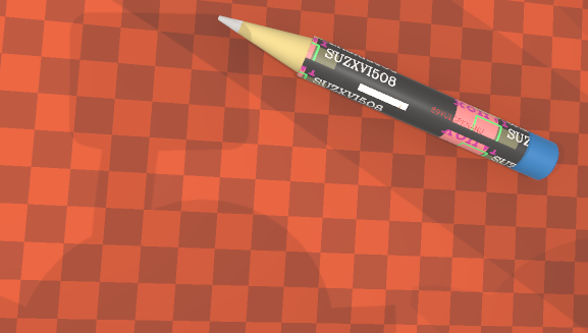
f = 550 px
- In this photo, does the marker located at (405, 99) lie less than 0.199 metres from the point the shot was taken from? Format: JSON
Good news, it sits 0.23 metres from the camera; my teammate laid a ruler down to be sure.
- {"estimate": false}
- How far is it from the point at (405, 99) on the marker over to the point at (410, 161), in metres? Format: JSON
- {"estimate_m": 0.033}
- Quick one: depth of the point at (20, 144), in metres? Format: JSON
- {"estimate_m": 0.232}
